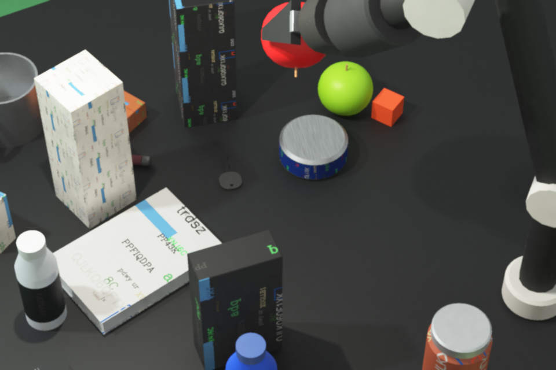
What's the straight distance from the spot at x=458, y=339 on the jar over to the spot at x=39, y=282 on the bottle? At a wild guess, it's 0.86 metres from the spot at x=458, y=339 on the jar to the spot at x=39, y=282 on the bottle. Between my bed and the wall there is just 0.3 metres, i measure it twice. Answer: 0.45 metres
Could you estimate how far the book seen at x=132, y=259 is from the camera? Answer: 1.57 metres
